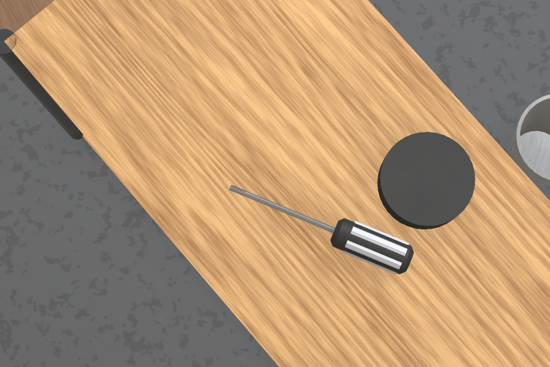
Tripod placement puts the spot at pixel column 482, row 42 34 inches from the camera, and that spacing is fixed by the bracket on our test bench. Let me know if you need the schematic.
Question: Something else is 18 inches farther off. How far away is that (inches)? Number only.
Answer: 52

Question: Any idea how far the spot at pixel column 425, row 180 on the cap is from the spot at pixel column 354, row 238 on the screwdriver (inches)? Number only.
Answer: 1.8

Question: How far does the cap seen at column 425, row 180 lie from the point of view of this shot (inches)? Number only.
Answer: 23.2

